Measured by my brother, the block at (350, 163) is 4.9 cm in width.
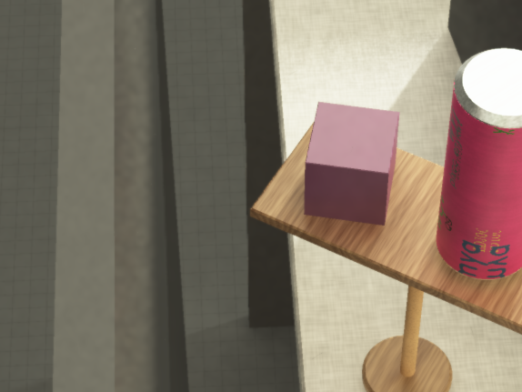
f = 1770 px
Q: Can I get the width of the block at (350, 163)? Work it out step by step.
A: Real size ≈ 4.9 cm (your figure)
So the width is 4.9 cm.
